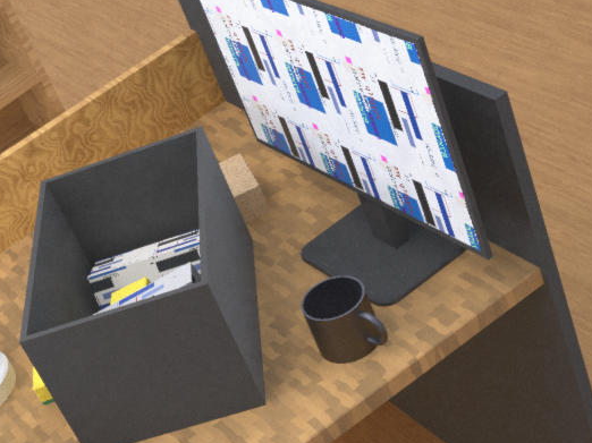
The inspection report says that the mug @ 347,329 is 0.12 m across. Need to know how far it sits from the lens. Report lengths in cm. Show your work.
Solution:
Real size: about 12.0 cm (as stated)
Edge pixels: (312, 334), (371, 305)
Size in pixels = sqrt((371 - 312)^2 + (334 - 305)^2) = 66 px
Focal length: about 1390 px
Distance from the camera = focal length * real size / size in pixels = 1390 * 12.0 / 66 = 252.7 cm
